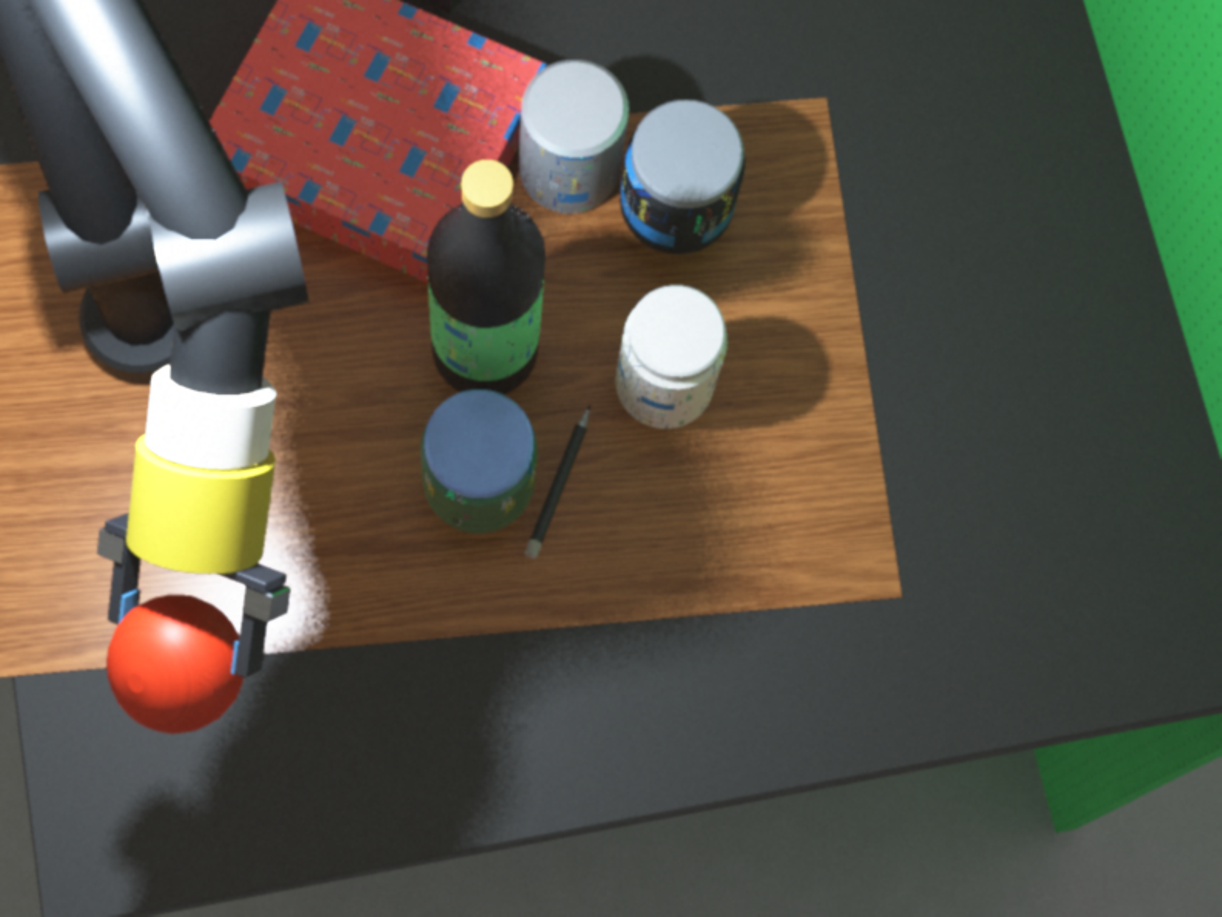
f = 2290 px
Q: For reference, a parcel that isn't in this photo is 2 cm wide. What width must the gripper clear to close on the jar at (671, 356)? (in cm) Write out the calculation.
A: Distance ≈ 152.6 cm
Opposite edges: (621, 347), (720, 367)
Size in the image = √((720 − 621)² + (367 − 347)²) = 101 px
Actual size = distance × size in the image ÷ focal length = 152.6 × 101 ÷ 2290 = 6.7 cm
